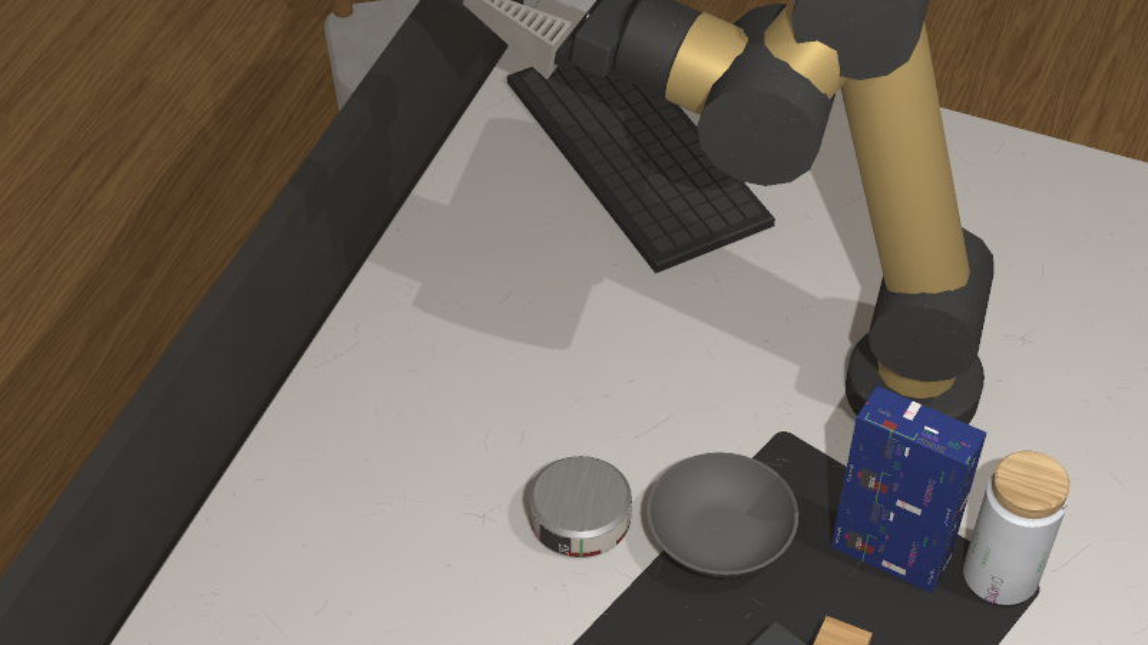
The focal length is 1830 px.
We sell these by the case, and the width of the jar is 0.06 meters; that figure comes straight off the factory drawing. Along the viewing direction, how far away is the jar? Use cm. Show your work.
True span ≈ 6.0 cm (from the question)
Opposite edges: (978, 515), (1053, 539)
Apparent span = √((1053 - 978)² + (539 - 515)²) = 79 px
Depth = focal length × true span / apparent span = 1830 × 6.0 / 79 = 139.0 cm
